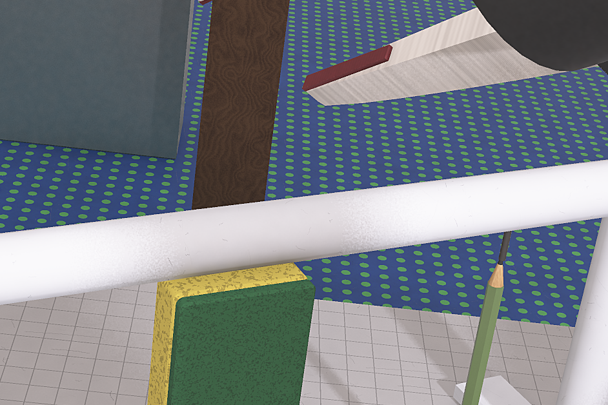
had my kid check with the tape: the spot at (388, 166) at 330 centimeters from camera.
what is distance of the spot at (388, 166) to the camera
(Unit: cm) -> 330 cm
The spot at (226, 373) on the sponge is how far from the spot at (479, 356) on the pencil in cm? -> 14.6 cm
